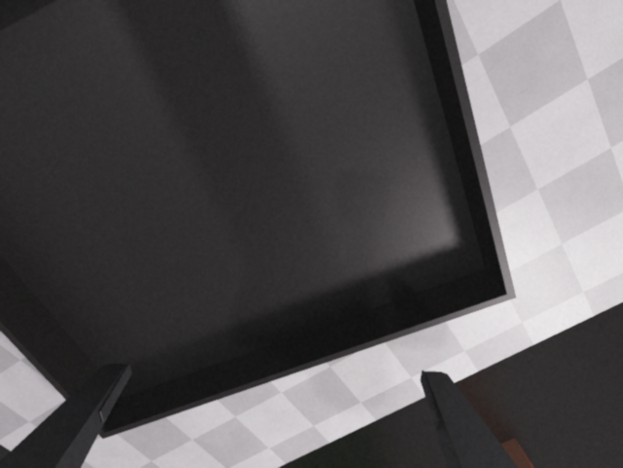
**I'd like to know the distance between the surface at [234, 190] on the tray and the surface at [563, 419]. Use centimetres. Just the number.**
186.1

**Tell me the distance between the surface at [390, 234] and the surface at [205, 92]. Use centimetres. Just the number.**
14.5

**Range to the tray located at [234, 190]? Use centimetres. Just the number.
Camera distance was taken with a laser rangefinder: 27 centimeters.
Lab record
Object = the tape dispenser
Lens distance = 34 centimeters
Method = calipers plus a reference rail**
27

